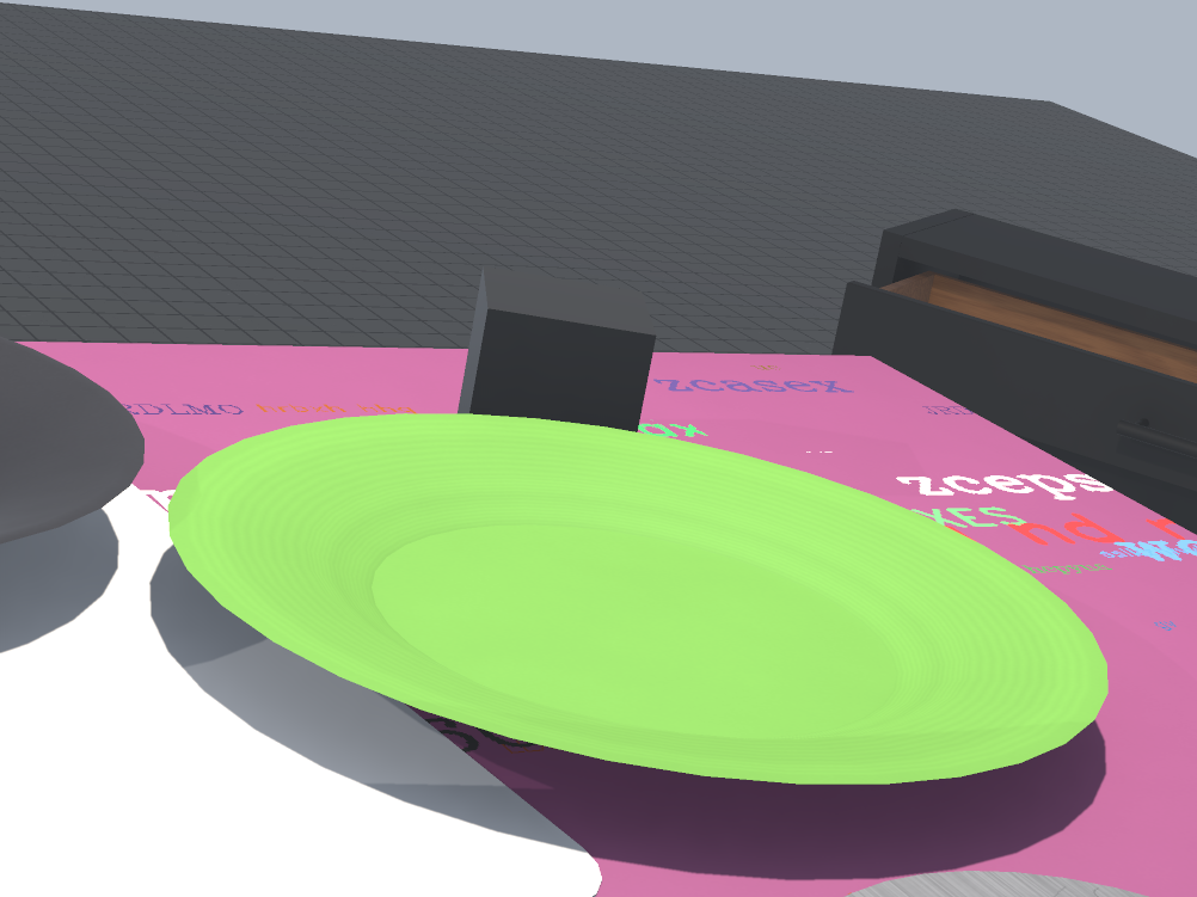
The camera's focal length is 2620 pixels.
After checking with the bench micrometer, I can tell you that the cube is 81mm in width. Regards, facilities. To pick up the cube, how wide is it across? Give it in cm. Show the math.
Real size = 8.1 cm (given)
So the width is 8.1 cm.
